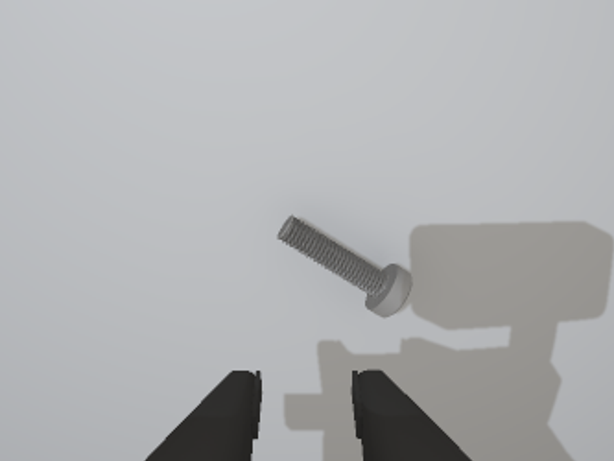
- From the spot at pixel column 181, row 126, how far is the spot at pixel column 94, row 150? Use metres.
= 0.028
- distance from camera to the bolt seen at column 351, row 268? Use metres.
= 0.145
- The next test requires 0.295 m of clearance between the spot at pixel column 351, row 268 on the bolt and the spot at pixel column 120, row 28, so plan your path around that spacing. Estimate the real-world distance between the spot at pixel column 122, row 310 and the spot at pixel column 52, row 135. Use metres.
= 0.06
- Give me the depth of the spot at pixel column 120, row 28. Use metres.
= 0.13
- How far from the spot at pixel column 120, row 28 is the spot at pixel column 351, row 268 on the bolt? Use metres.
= 0.092
